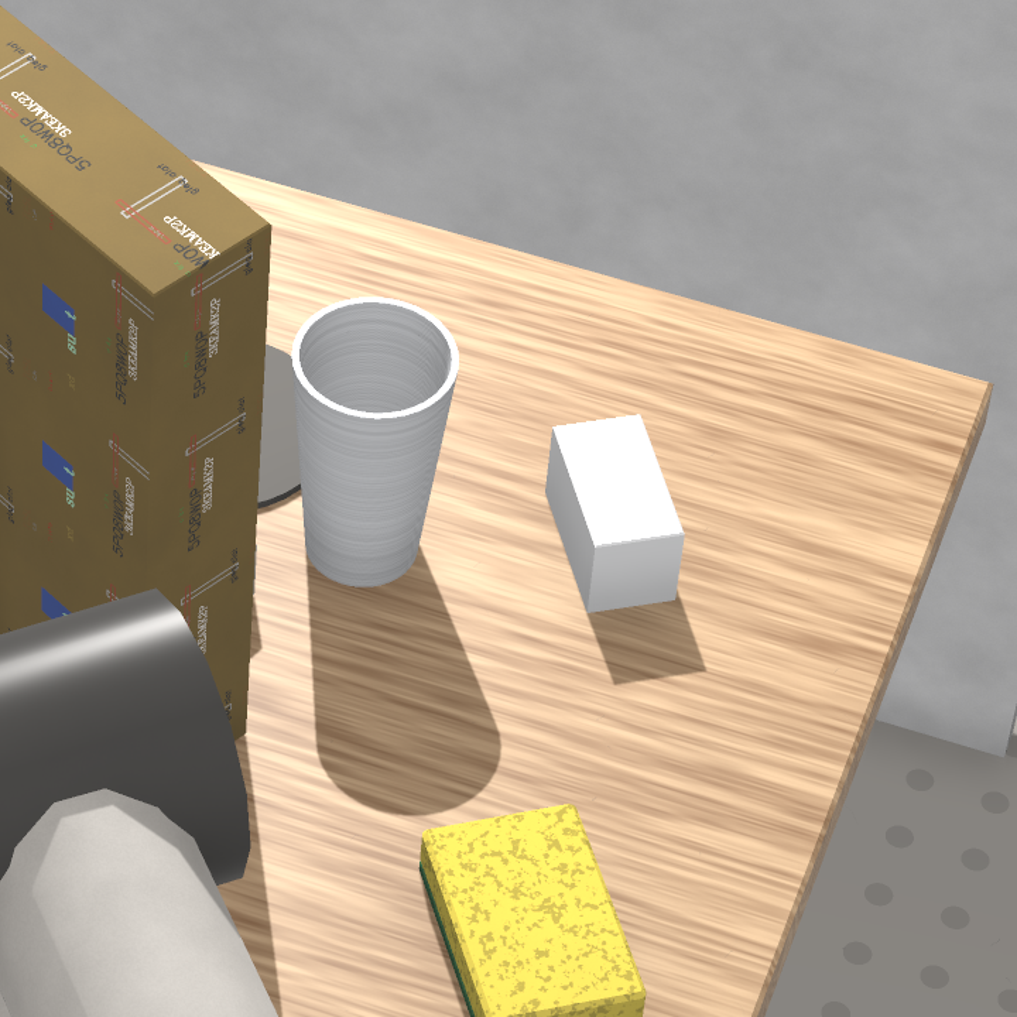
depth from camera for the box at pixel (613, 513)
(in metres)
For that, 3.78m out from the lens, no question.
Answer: 3.78
